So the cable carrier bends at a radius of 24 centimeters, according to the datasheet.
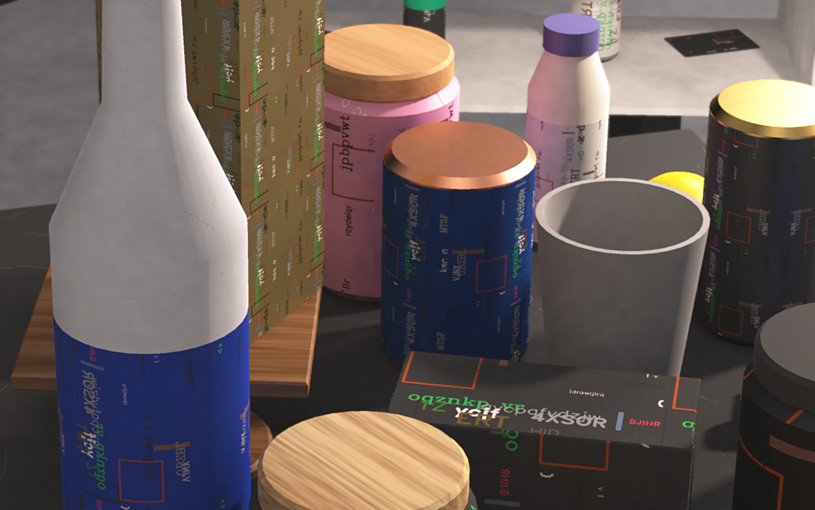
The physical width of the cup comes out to 7.2 centimeters.
